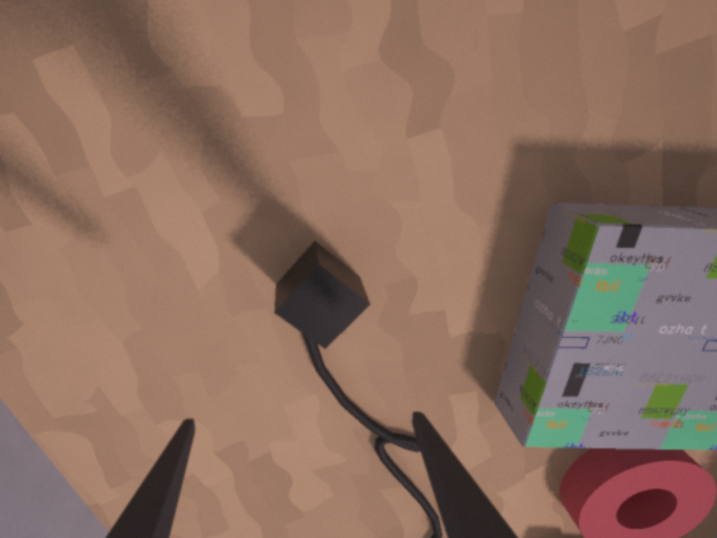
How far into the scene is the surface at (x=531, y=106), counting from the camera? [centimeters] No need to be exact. 18
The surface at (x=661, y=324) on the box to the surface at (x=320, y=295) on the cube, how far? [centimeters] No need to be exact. 14
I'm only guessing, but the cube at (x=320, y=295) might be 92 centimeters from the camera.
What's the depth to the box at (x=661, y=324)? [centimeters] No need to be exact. 19
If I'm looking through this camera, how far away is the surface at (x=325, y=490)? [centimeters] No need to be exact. 25
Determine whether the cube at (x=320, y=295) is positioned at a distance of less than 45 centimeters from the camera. yep
